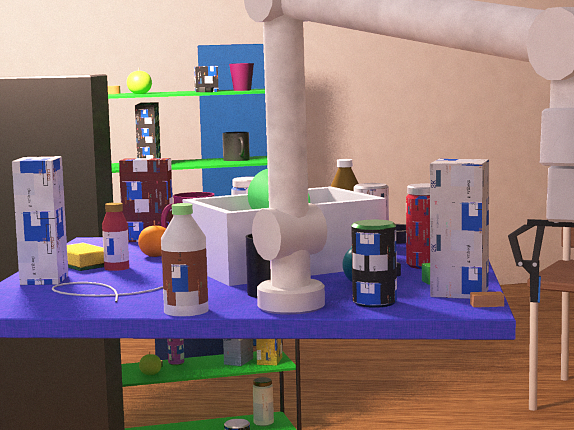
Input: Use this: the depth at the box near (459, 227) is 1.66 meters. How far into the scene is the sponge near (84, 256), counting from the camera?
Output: The depth is 1.97 meters.
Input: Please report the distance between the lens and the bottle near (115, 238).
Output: The depth is 1.95 meters.
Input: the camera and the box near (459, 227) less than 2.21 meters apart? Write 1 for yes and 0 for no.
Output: 1
